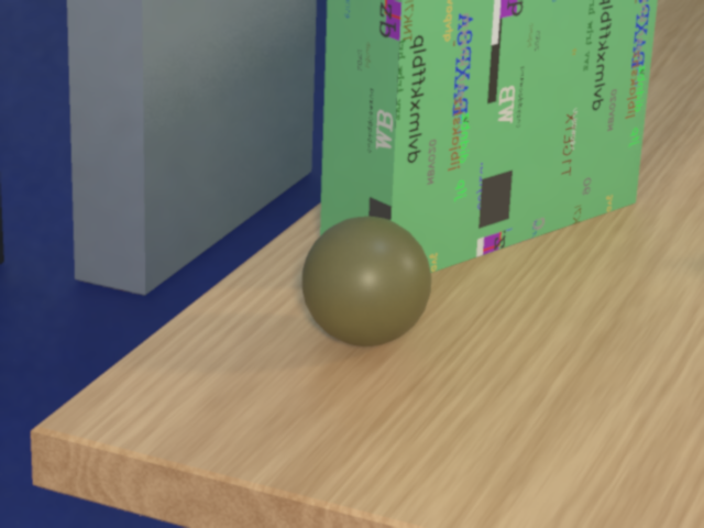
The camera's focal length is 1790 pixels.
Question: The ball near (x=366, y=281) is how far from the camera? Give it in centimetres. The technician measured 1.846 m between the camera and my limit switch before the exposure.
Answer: Roughly 80.4 cm.

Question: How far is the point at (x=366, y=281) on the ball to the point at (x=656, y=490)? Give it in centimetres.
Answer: Roughly 16.3 cm.

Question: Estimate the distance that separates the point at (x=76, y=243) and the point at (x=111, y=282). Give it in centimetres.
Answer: Roughly 7.8 cm.

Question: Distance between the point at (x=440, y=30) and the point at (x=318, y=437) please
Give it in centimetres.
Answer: Roughly 22.2 cm.

